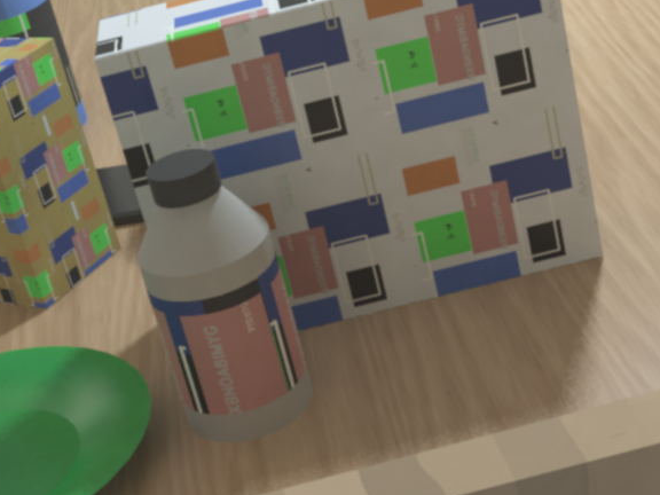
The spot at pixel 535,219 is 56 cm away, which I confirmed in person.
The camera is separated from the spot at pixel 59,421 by 55 cm.
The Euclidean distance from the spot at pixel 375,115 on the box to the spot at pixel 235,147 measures 5 cm.
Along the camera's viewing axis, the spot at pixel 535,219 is 56 cm out.
